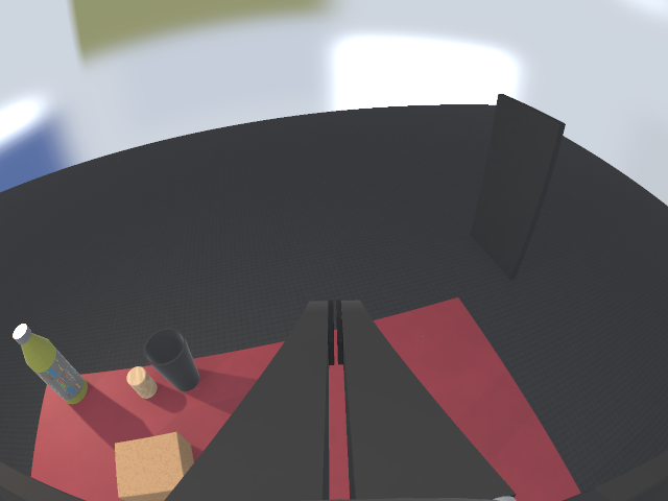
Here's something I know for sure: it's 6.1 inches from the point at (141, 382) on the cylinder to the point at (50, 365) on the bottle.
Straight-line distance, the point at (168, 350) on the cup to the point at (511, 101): 72 inches.
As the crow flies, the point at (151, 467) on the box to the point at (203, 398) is 5.8 inches.
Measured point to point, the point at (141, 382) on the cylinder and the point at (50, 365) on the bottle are 6.1 inches apart.
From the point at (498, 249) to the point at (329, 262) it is 40.8 inches.
